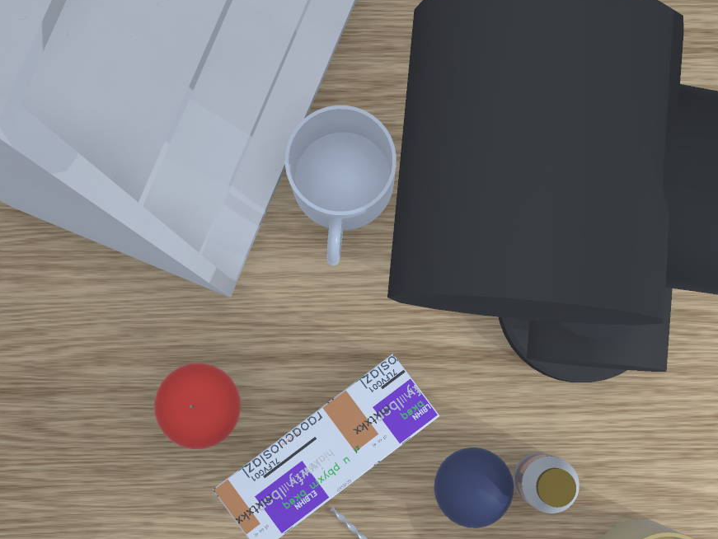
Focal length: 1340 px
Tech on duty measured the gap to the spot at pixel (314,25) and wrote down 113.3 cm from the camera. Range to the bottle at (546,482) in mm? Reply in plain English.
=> The bottle at (546,482) has a depth from the camera of 1005 mm.
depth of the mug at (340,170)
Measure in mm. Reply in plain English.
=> Measured from the camera, the mug at (340,170) is 1131 mm away.
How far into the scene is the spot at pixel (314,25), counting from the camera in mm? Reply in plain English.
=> Along the camera's viewing axis, the spot at pixel (314,25) is 1133 mm out.
